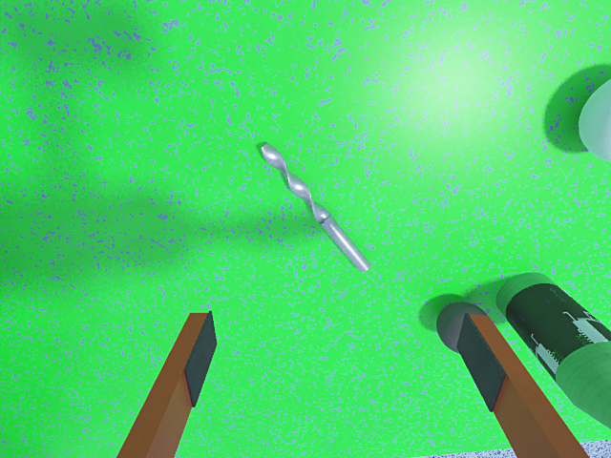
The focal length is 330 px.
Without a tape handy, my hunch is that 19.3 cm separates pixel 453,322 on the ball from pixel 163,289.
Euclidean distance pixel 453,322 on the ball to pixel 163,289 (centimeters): 22.8
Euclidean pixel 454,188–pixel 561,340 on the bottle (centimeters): 11.4
